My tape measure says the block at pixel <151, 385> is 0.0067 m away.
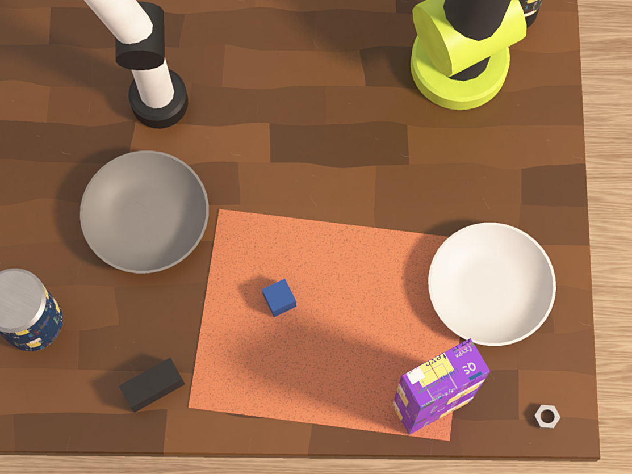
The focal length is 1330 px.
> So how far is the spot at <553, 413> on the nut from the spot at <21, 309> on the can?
0.62 m
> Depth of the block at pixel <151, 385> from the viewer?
Roughly 1.53 m. The 0.0067 m figure must have the wrong number or unit.
